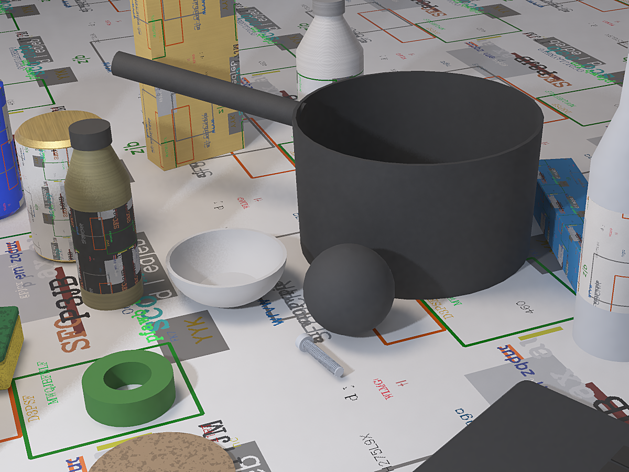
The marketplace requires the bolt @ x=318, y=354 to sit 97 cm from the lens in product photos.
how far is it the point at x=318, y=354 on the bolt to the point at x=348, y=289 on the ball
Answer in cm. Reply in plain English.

In the real scene, the point at x=318, y=354 on the bolt and the point at x=348, y=289 on the ball are separated by 5 cm, point to point.

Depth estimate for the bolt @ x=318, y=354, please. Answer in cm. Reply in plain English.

The camera is separated from the bolt @ x=318, y=354 by 73.3 cm.

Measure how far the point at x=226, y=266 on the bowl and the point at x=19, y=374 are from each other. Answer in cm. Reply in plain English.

Going straight from the point at x=226, y=266 on the bowl to the point at x=19, y=374 covers 19.1 cm.

